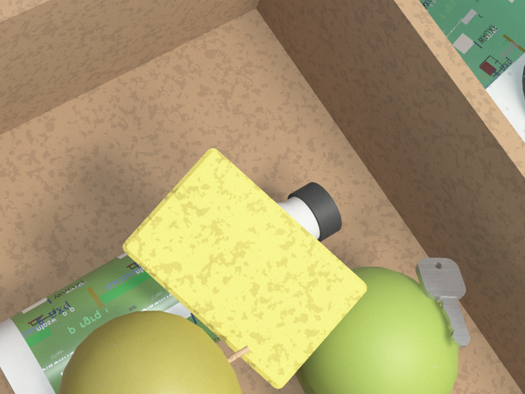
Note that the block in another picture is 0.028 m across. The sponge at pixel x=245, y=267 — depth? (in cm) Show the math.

Actual span ≈ 6.0 cm
Edges: (199, 319), (291, 216)
Span in pixels = √((291 - 199)² + (319 - 216)²) = 138 px
Focal length ≈ 870 px
Distance = focal length × actual span / span in pixels = 870 × 6.0 / 138 = 37.8 cm
